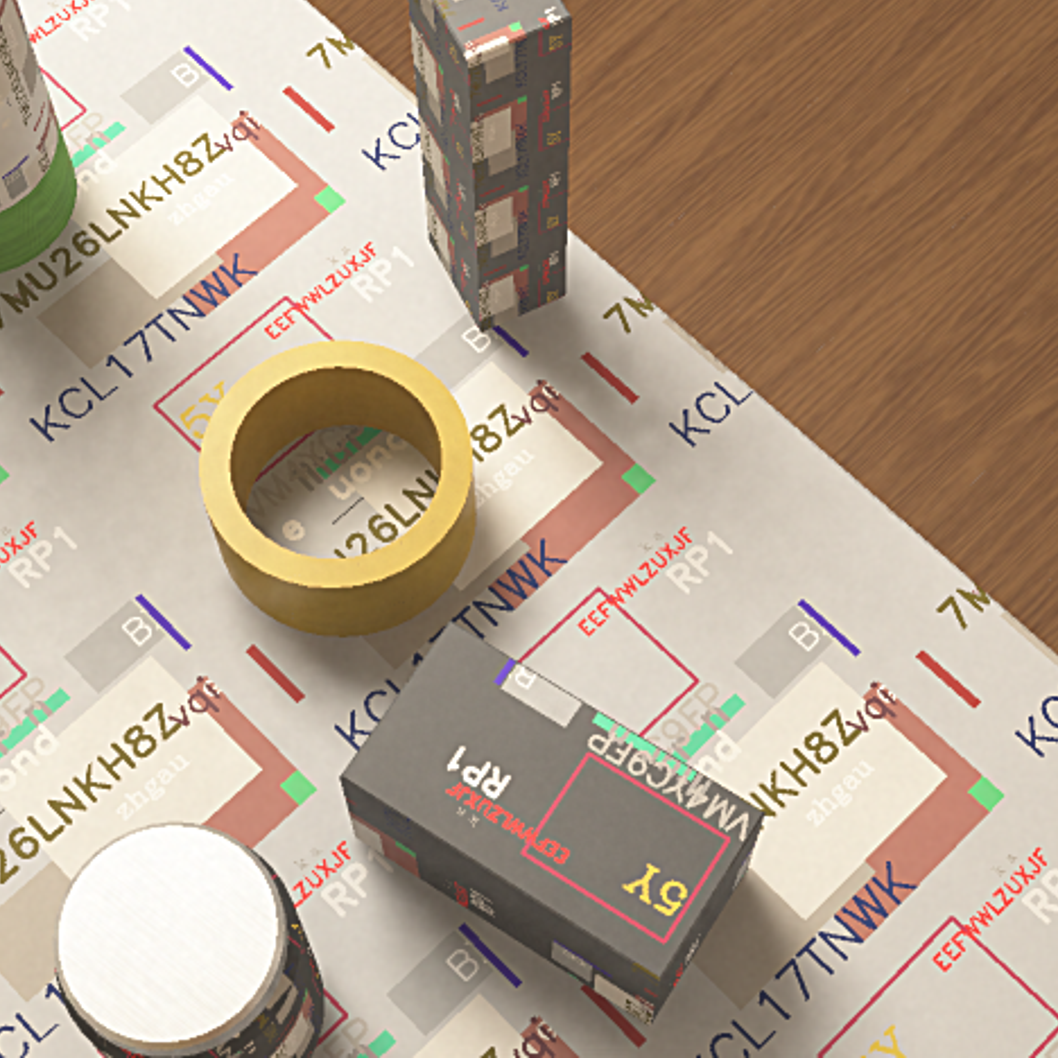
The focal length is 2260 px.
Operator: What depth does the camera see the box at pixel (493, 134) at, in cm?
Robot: 76.2 cm.
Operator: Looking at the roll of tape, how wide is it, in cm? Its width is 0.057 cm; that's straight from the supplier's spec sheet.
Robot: Roughly 9.5 cm. The 0.057 cm figure must have the wrong number or unit.
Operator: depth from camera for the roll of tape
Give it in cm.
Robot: 84.7 cm.
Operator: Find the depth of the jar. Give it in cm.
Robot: 66.9 cm.
